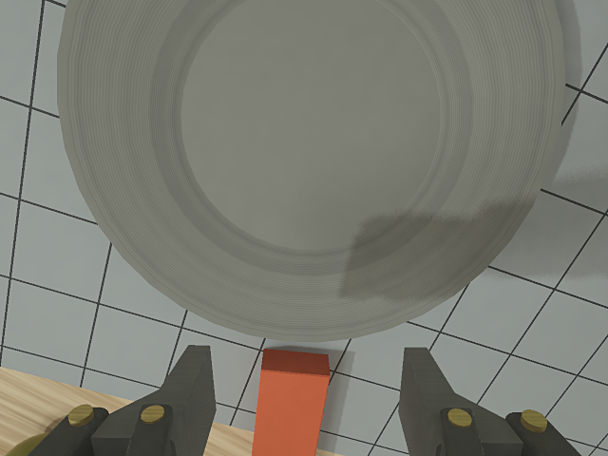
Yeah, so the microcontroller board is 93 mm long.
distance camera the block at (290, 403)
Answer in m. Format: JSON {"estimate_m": 0.182}
